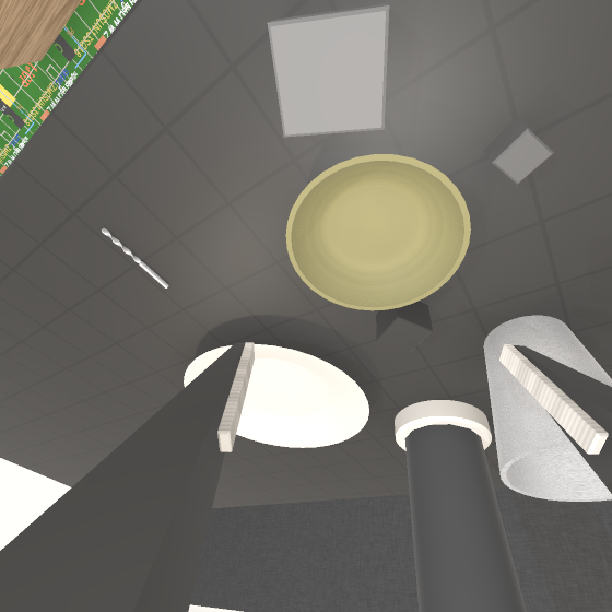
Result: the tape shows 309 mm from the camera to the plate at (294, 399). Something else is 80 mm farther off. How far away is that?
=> 389 mm
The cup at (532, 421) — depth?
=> About 163 mm
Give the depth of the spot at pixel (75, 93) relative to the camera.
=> About 158 mm
